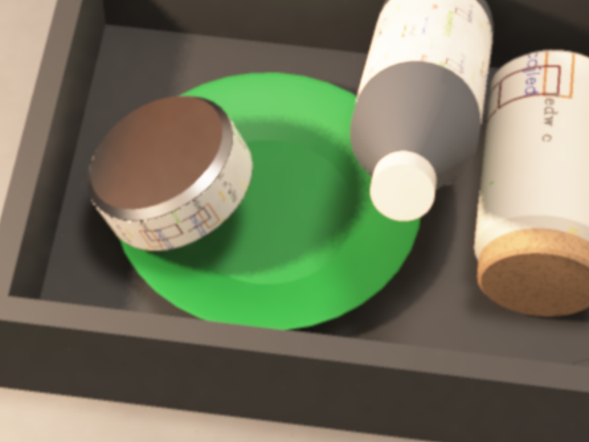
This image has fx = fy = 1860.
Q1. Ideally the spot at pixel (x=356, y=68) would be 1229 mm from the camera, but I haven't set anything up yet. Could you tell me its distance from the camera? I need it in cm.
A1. 109.8

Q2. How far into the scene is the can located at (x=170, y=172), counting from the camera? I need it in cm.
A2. 97.1

